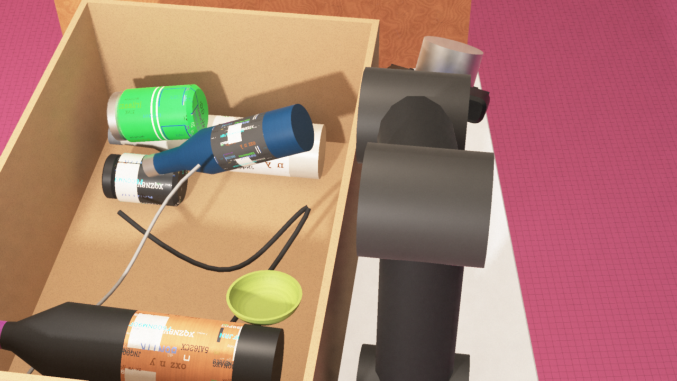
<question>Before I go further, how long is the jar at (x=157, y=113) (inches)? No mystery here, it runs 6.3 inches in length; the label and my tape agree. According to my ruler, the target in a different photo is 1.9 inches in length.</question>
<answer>6.3 inches</answer>
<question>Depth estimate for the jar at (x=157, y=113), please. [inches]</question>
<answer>approximately 65.5 inches</answer>
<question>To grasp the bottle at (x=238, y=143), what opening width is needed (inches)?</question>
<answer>approximately 2.8 inches</answer>
